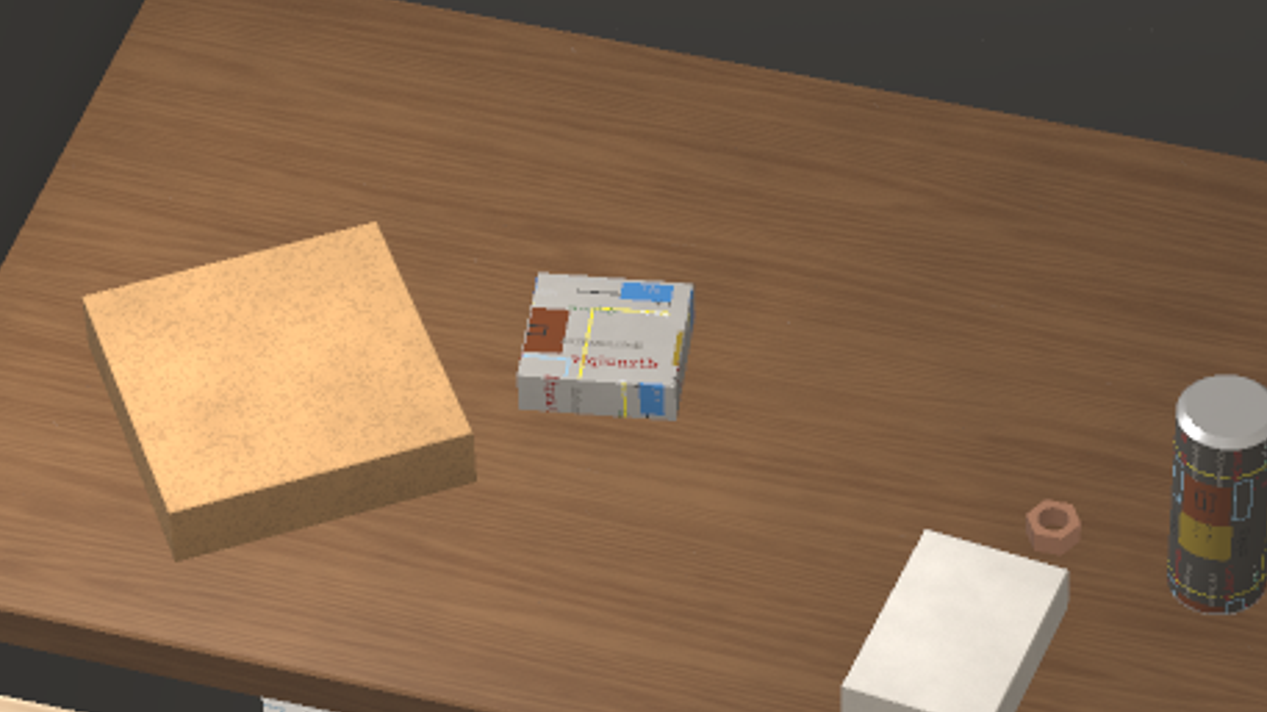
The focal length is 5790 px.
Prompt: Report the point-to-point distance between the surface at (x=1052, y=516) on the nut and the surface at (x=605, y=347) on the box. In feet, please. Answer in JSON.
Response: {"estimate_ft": 0.9}

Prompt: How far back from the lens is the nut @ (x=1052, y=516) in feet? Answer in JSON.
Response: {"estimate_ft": 10.1}

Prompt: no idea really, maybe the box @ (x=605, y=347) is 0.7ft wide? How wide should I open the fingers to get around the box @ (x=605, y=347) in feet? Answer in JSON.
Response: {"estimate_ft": 0.3}

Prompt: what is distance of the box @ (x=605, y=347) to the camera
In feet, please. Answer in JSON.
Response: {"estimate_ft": 10.3}

